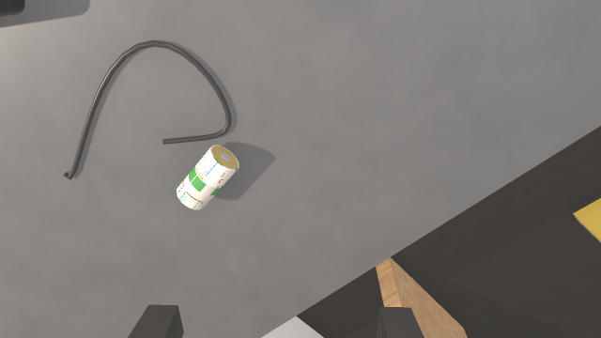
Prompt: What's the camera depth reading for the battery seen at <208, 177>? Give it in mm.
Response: About 356 mm from the camera.

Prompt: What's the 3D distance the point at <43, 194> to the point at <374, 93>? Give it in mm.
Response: It comes to 364 mm.

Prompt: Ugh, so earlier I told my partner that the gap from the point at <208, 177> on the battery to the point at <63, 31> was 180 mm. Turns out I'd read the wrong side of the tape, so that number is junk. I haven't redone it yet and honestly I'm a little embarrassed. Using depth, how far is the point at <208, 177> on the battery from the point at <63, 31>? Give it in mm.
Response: They're about 176 mm apart.

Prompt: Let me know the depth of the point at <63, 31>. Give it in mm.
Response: Roughly 328 mm.

